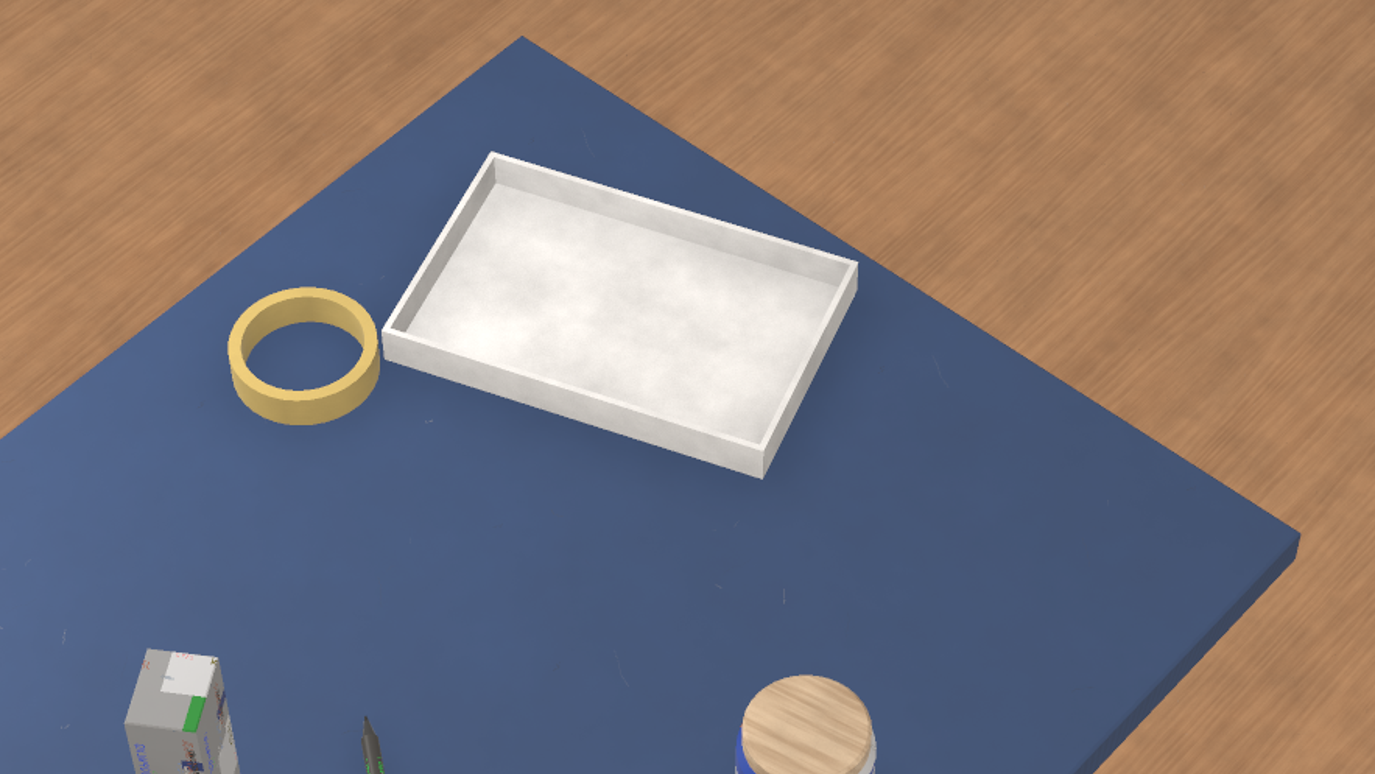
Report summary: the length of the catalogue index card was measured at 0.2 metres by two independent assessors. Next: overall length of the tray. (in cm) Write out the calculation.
Depth ~ 213.6 cm
Edges: (431, 250), (814, 372)
Size in the image = sqrt((814 - 431)**2 + (372 - 250)**2) = 402 px
Focal length ~ 3420 px
Actual size = depth * size in the image / focal length = 213.6 * 402 / 3420 = 25.1 cm
